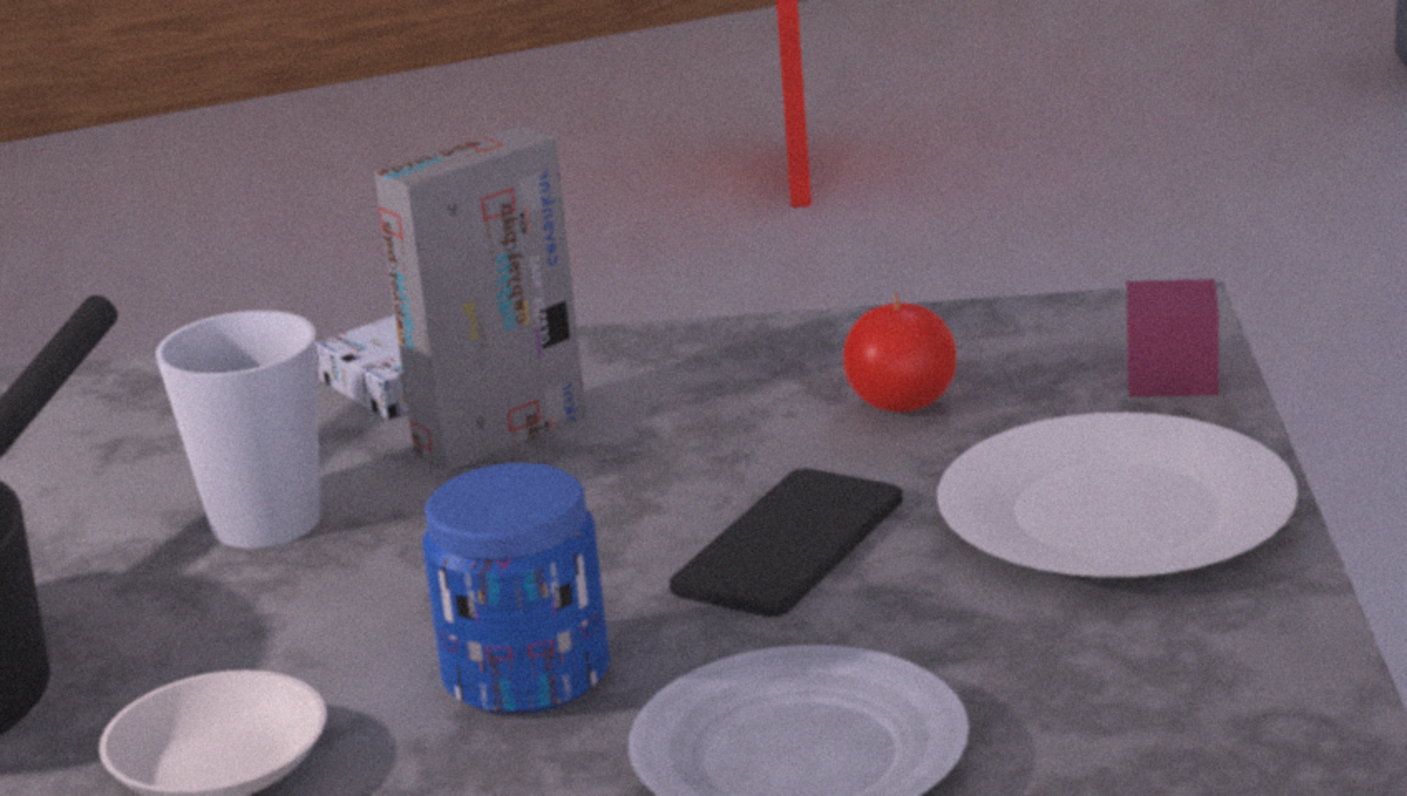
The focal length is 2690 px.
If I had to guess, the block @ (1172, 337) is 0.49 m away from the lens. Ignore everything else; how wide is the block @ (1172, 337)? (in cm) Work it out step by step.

Depth ≈ 160.4 cm
Edges: (1126, 339), (1218, 337)
Span in the image = √((1218 − 1126)² + (339 − 337)²) = 92 px
Physical span = depth × span in the image ÷ focal length = 160.4 × 92 ÷ 2690 = 5.5 cm
